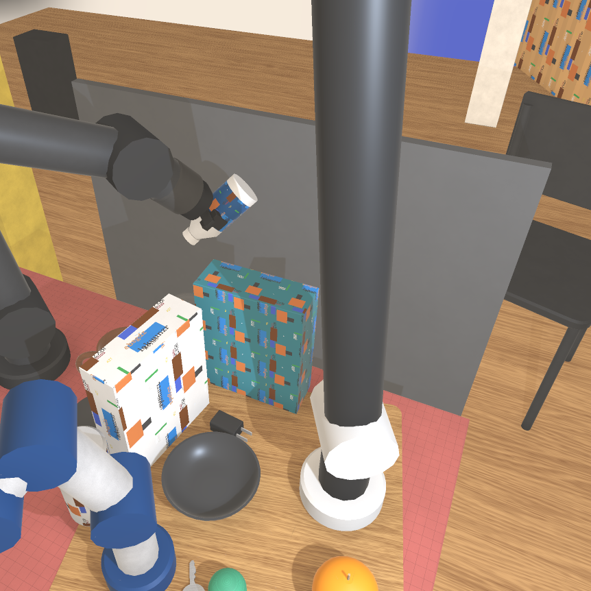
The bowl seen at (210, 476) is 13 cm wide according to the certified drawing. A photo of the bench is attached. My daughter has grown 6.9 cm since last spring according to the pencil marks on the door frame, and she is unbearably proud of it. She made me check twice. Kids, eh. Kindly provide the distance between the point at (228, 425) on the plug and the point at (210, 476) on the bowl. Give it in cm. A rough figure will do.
8
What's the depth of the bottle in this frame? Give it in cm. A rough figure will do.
94
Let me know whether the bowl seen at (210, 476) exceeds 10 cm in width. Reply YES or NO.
YES
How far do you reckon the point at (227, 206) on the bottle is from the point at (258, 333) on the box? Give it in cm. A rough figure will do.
26
